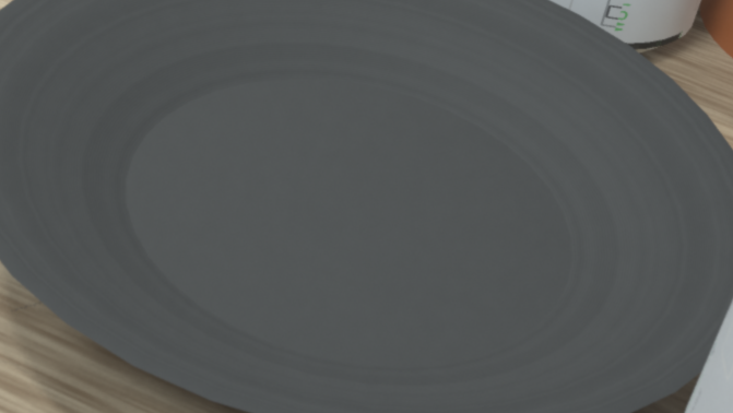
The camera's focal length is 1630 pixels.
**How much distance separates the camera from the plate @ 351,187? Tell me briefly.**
About 38.5 centimetres.

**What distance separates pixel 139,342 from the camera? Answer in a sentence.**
That's 30.8 centimetres.

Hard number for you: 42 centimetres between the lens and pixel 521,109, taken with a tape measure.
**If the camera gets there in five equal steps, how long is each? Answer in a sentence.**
That would be 8.4 centimetres.

